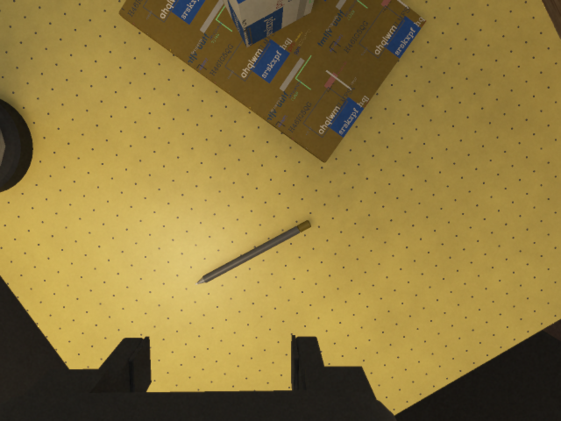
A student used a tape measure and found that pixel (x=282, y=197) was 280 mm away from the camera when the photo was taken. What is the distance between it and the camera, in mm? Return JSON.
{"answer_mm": 280}
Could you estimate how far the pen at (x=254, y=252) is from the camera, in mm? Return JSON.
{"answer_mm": 278}
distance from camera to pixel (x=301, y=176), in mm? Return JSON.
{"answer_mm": 279}
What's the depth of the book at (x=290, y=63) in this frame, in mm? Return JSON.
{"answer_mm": 260}
